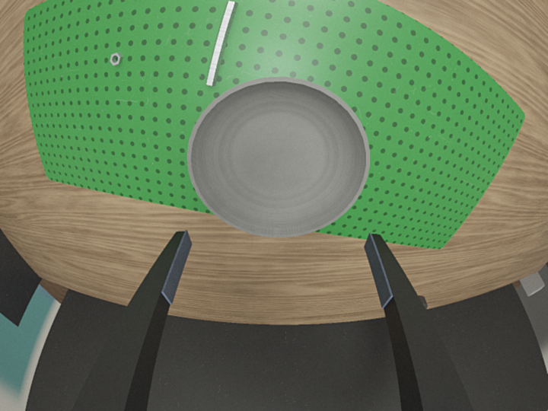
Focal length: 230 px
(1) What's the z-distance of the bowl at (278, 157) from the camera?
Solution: 178 millimetres from the camera.
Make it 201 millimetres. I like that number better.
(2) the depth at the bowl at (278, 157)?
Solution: Approximately 178 millimetres.
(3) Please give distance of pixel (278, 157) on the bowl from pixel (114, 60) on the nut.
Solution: I'd say 161 millimetres.
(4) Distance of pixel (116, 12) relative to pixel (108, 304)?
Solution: approx 778 millimetres
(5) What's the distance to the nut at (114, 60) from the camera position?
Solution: I'd say 122 millimetres.
